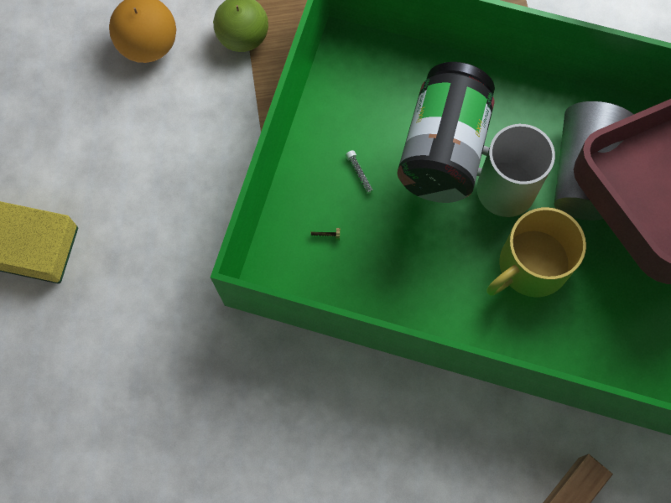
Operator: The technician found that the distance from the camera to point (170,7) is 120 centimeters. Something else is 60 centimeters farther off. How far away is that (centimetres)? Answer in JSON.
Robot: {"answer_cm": 180}
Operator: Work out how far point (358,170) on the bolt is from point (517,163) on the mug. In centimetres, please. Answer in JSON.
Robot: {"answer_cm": 18.7}
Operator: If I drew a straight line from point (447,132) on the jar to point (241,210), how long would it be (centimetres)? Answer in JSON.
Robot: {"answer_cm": 22.9}
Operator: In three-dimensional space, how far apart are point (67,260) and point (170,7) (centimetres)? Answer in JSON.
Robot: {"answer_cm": 35.1}
